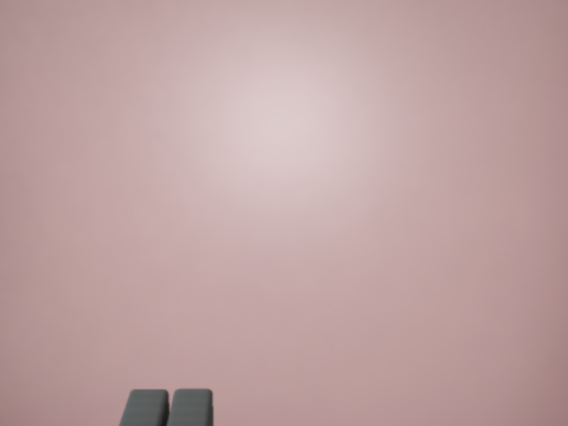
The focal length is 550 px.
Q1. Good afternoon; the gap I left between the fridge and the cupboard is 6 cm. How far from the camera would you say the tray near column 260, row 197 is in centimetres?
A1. Looks like 16.7 cm.

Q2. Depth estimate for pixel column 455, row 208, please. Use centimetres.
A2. Roughly 16.6 cm from the viewpoint.

